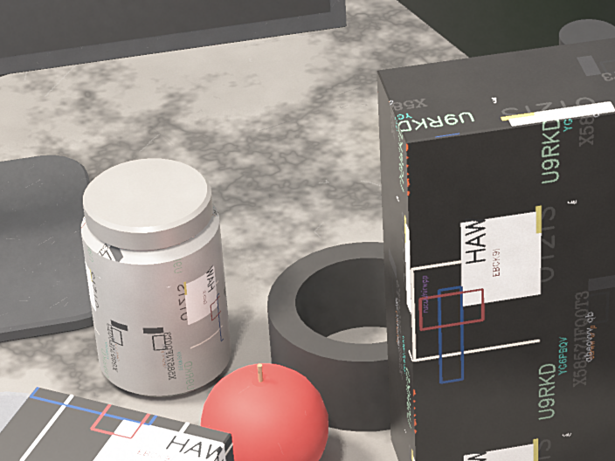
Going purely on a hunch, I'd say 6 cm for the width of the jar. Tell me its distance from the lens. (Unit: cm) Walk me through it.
Physical size: about 7.1 cm
Endpoints: (88, 284), (224, 271)
Apparent size = sqrt((224 - 88)^2 + (284 - 271)^2) = 137 px
Focal length: about 2390 px
Distance = focal length * physical size / apparent size = 2390 * 7.1 / 137 = 123.9 cm
